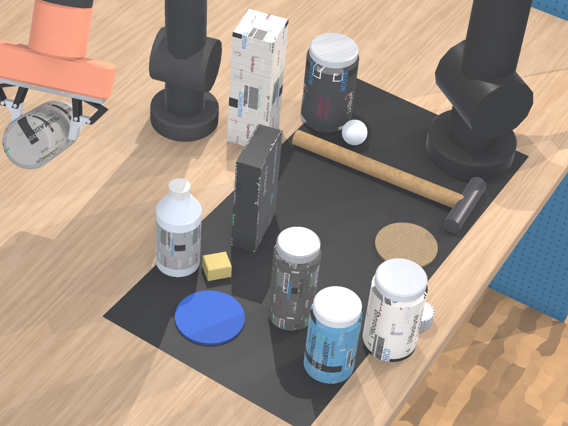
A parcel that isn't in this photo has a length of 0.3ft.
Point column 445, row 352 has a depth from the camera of 9.2ft.
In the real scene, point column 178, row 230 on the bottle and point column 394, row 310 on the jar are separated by 1.1ft, point to point.
